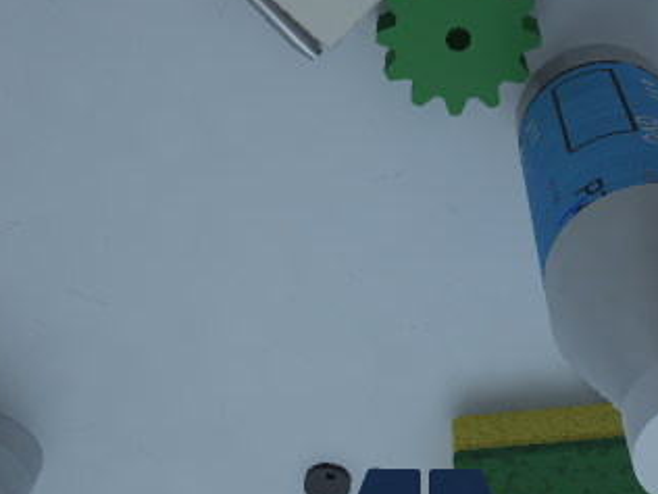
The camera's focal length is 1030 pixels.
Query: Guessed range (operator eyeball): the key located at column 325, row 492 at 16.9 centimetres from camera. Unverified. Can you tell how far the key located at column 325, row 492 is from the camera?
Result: It's 42.5 centimetres away.
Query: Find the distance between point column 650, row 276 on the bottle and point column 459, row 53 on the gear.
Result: Straight line: 11.7 centimetres.
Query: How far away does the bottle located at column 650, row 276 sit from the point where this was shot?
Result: Estimated at 21.7 centimetres.
